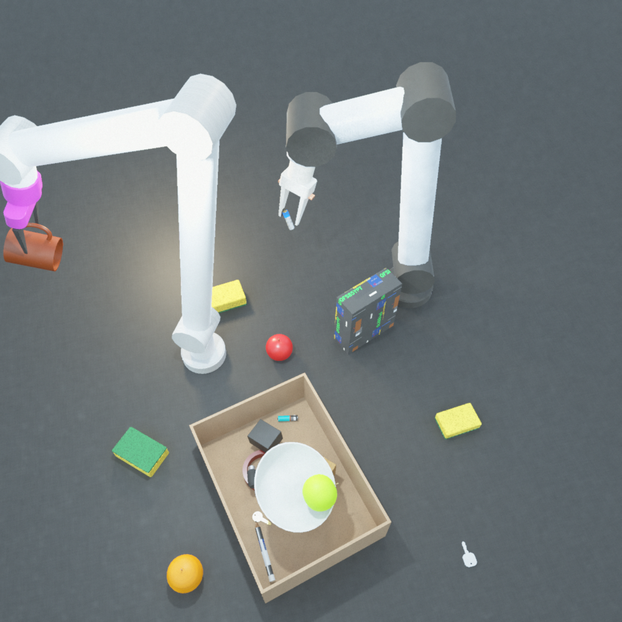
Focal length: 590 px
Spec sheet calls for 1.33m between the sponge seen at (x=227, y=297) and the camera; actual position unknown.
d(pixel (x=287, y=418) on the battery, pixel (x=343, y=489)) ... 0.22m
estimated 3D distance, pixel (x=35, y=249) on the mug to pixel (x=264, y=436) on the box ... 0.7m
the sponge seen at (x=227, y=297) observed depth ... 1.66m
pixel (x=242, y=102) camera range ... 2.22m
